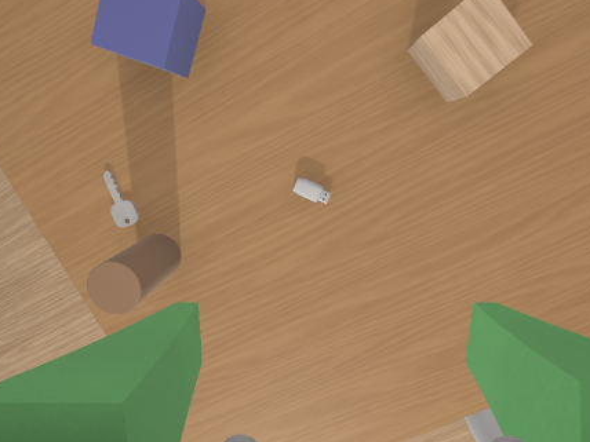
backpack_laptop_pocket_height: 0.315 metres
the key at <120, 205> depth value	0.314 metres
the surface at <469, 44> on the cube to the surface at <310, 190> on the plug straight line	0.127 metres
